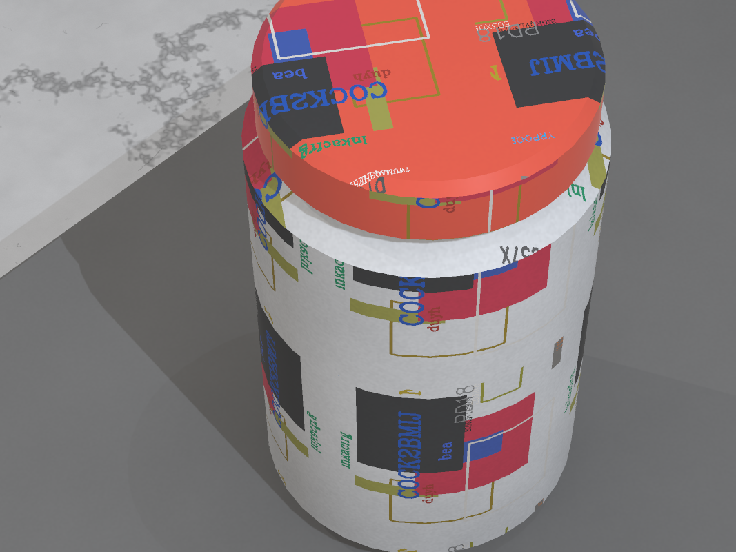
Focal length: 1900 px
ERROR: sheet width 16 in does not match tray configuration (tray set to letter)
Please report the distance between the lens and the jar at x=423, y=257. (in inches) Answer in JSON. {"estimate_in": 12.9}
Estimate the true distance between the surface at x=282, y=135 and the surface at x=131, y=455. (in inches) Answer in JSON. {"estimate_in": 5}
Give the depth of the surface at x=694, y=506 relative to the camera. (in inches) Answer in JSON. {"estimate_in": 16.4}
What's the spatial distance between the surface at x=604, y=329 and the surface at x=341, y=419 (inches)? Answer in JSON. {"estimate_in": 3.9}
